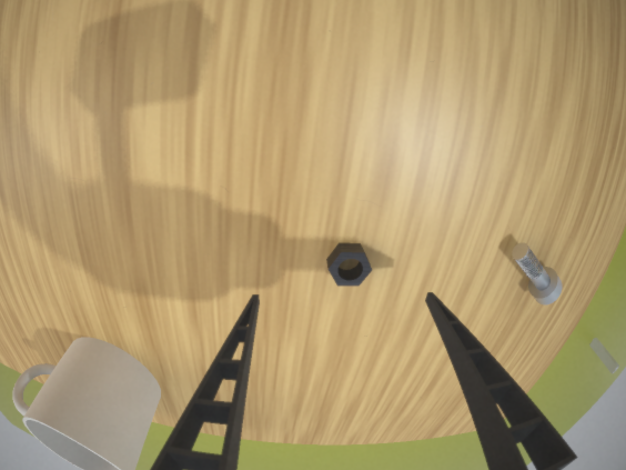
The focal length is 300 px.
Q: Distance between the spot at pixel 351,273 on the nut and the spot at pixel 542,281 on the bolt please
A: 12.4 centimeters
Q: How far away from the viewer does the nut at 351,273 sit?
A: 15.3 centimeters
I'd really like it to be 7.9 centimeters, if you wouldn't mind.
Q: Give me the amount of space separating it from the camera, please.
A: 15.3 centimeters
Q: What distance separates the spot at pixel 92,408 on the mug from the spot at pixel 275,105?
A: 20.7 centimeters
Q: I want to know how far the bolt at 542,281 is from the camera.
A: 14.8 centimeters
